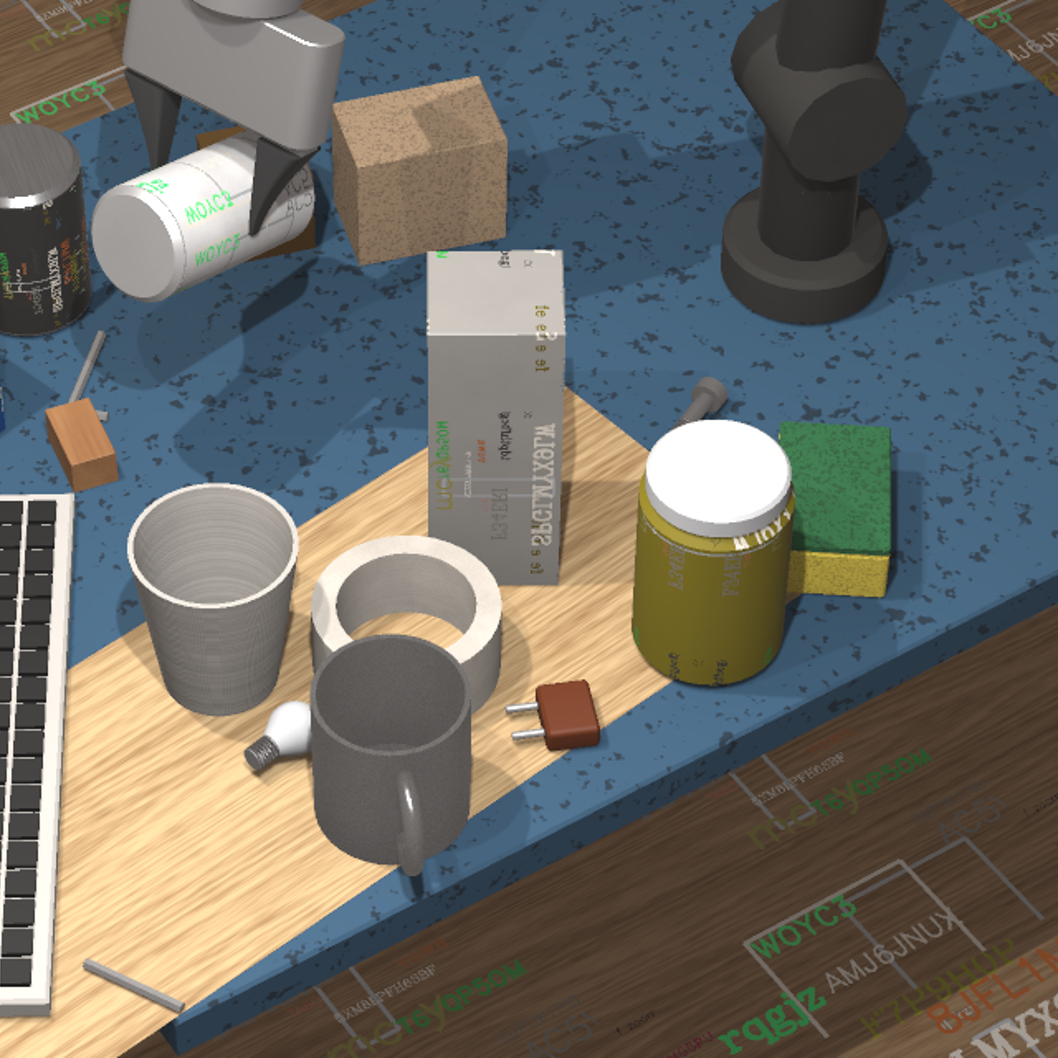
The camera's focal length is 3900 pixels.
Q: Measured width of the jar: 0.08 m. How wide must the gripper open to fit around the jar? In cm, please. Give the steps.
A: Real size = 8.0 cm (given)
No estimate is needed, so the answer is 8.0 cm.
